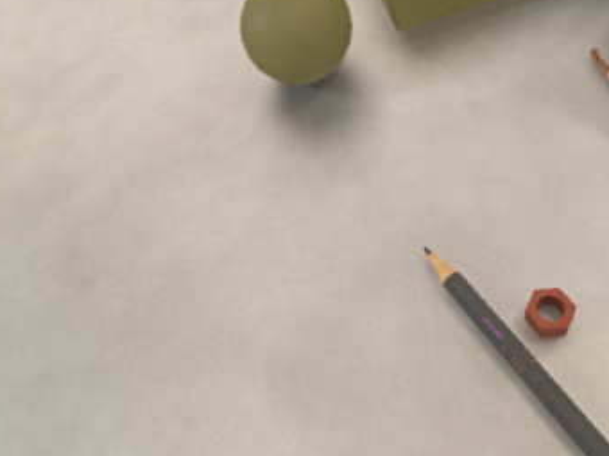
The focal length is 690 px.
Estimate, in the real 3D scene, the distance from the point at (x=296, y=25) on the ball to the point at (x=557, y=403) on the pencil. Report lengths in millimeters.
approximately 194 millimeters
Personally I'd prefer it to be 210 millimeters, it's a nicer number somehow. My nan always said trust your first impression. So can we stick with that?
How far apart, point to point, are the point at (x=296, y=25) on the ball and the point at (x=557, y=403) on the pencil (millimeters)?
approximately 194 millimeters
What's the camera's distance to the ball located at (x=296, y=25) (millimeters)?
approximately 313 millimeters
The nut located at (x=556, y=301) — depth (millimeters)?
approximately 259 millimeters
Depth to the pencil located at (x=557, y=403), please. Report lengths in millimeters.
approximately 236 millimeters
